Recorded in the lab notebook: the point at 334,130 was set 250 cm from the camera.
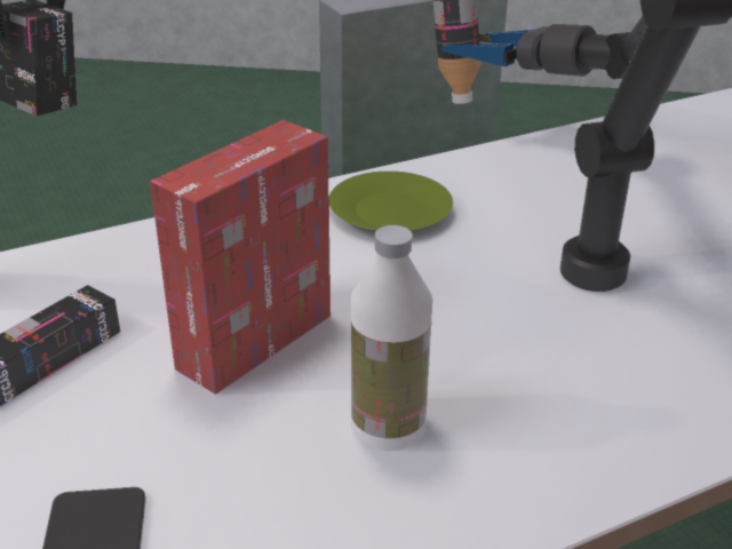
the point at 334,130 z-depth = 250 cm
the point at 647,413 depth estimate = 91 cm
